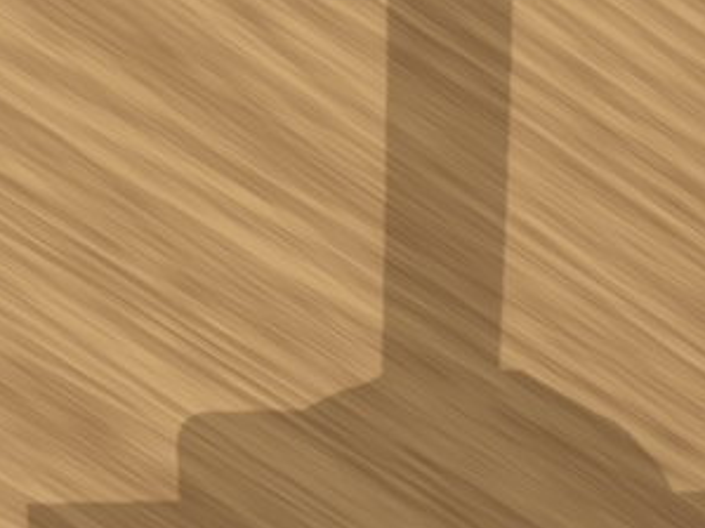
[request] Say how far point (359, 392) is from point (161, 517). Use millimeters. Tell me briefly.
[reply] roughly 41 millimeters
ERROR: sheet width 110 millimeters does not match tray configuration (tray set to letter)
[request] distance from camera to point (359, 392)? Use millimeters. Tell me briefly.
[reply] 197 millimeters, roughly.
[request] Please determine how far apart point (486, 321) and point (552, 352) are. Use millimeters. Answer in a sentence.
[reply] They're about 12 millimeters apart.
